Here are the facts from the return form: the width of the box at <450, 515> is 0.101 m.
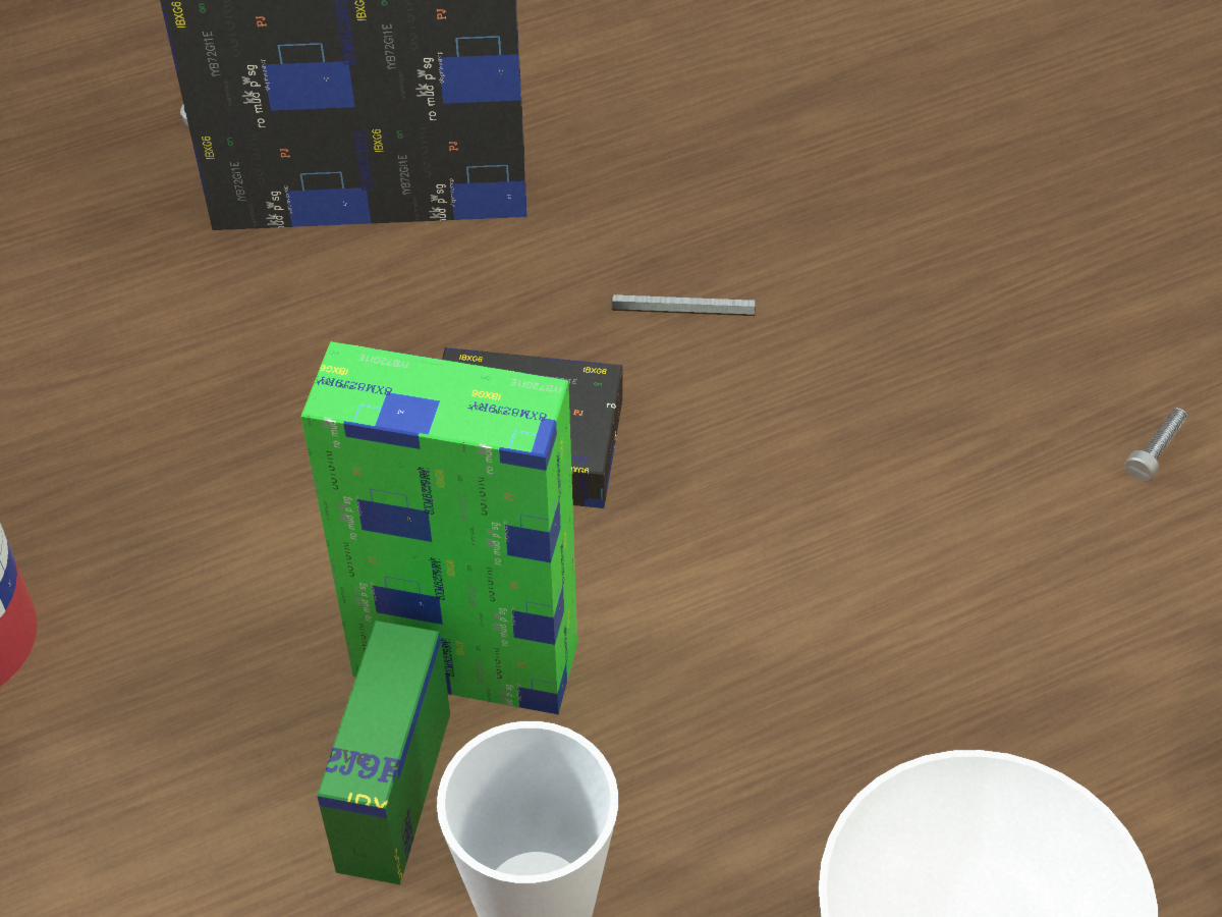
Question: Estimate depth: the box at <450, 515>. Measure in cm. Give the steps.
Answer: Actual span ~ 10.1 cm, as given
Endpoints: (324, 532), (572, 523)
Span in the image = sqrt((572 - 324)**2 + (532 - 523)**2) = 248 px
Focal length ~ 2030 px
Depth = focal length * actual span / span in the image = 2030 * 10.1 / 248 = 82.7 cm
